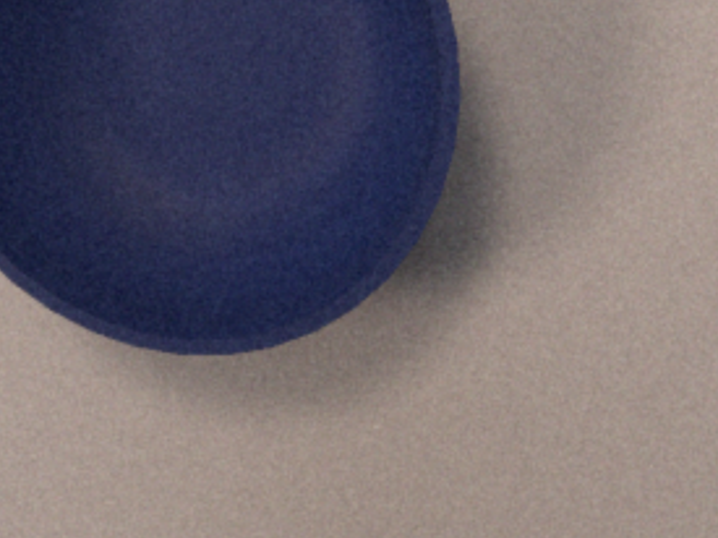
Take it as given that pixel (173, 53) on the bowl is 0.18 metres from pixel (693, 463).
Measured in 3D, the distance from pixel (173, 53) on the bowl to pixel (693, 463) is 0.18 metres.
